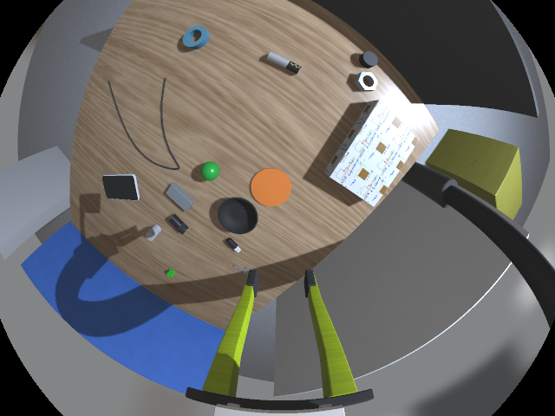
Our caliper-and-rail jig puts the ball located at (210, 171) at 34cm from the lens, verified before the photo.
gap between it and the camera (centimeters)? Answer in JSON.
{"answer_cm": 34}
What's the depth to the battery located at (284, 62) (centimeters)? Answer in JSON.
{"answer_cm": 26.7}
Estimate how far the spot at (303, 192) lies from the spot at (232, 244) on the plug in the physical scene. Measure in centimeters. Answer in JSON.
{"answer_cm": 21.2}
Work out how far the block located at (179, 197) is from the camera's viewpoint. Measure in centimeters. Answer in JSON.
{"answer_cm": 38.7}
